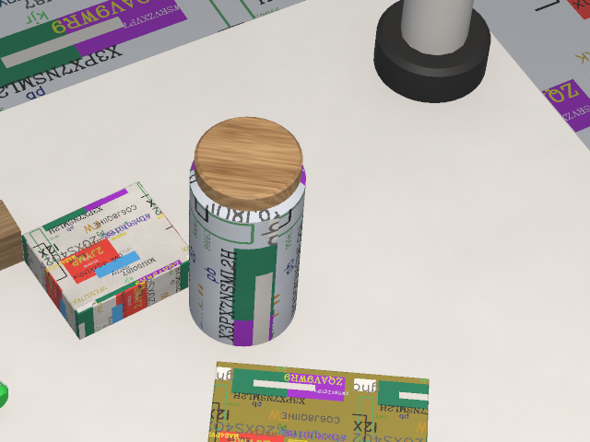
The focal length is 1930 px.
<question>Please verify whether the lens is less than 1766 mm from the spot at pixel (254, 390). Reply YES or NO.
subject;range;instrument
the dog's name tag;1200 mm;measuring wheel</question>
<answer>YES</answer>
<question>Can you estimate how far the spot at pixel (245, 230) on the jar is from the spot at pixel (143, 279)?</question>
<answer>The straight-line distance between the spot at pixel (245, 230) on the jar and the spot at pixel (143, 279) is 119 mm.</answer>
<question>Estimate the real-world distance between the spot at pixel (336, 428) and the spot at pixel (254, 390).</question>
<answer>The vector from the spot at pixel (336, 428) to the spot at pixel (254, 390) has a length of 53 mm.</answer>
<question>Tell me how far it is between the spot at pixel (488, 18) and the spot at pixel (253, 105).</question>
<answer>The straight-line distance between the spot at pixel (488, 18) and the spot at pixel (253, 105) is 1207 mm.</answer>
